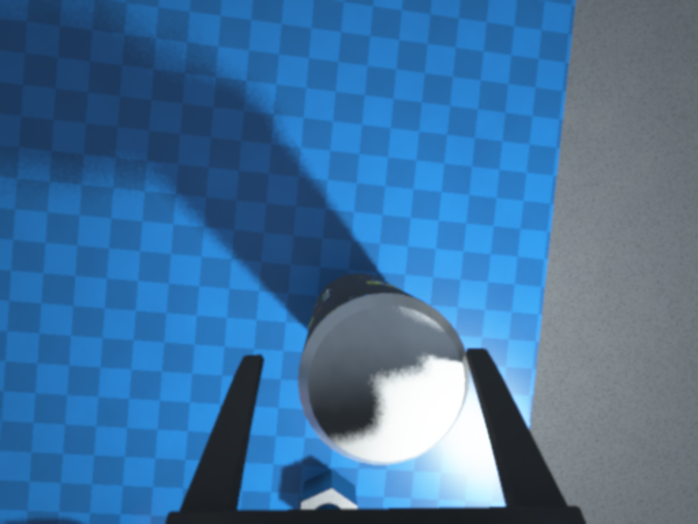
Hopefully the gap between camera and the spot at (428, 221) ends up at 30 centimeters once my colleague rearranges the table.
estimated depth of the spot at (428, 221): 24 centimeters.
